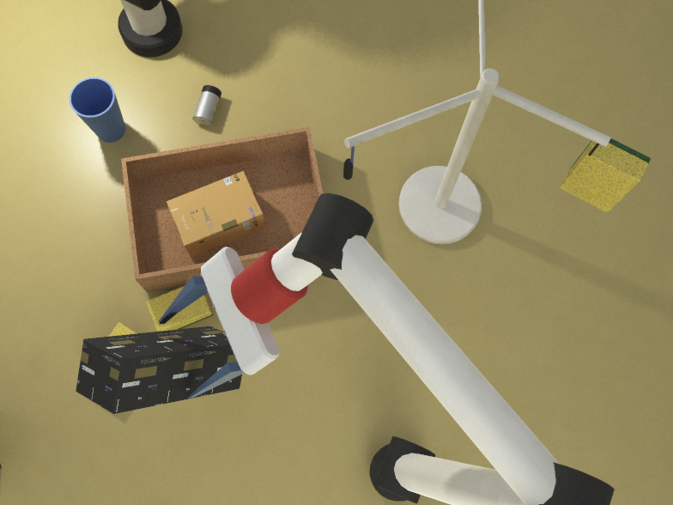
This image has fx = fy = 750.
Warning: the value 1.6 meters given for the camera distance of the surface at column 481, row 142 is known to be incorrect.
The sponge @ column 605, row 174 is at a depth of 0.896 meters.
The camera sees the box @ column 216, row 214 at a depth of 1.149 meters.
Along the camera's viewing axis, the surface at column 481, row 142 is 1.269 meters out.
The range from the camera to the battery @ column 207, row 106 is 1.247 meters.
